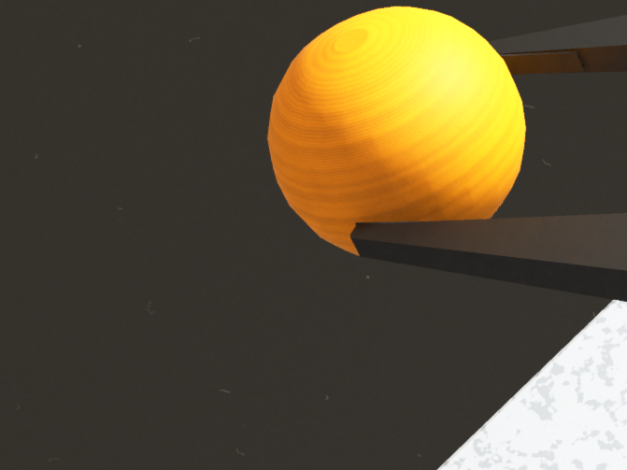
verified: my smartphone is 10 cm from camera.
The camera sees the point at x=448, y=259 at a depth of 96.2 cm.
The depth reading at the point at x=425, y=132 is 97.6 cm.
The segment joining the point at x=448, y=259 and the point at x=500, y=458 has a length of 42.1 cm.
